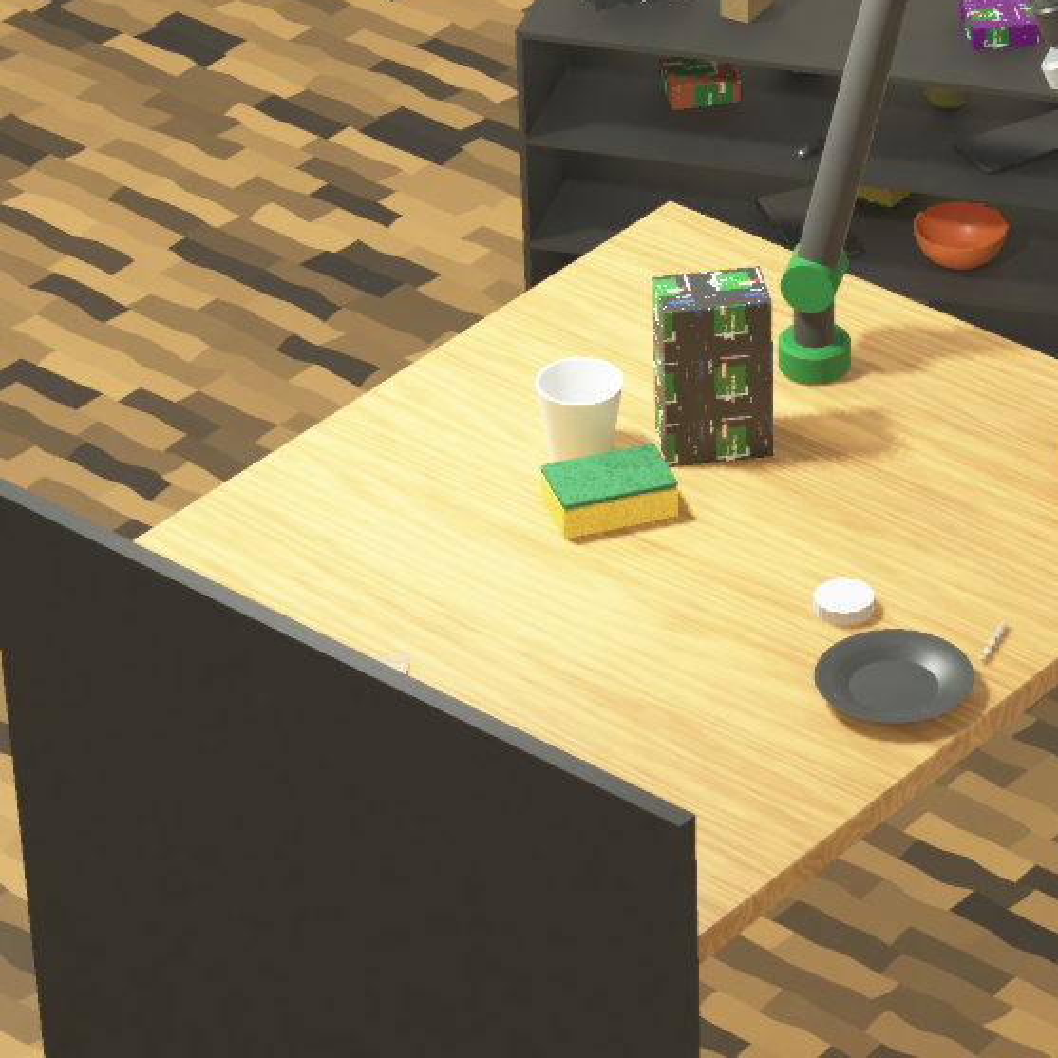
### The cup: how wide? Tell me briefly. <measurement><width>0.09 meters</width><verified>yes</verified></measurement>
0.09 meters

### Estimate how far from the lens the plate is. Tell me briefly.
It's 5.69 meters away.

